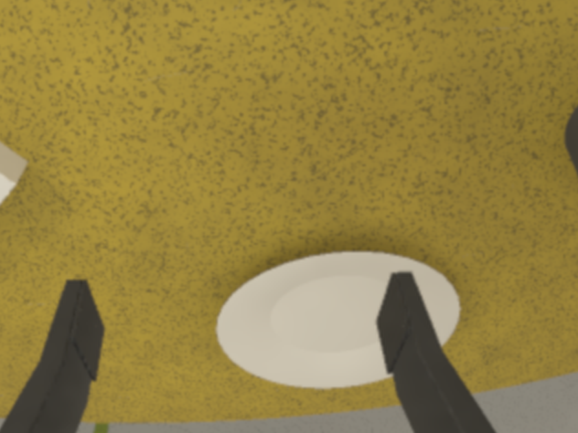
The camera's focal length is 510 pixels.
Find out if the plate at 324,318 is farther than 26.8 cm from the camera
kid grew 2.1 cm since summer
yes
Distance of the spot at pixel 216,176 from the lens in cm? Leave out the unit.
27.7
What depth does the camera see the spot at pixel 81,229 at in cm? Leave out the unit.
30.3
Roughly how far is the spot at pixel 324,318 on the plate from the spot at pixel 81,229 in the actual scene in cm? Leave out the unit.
18.4
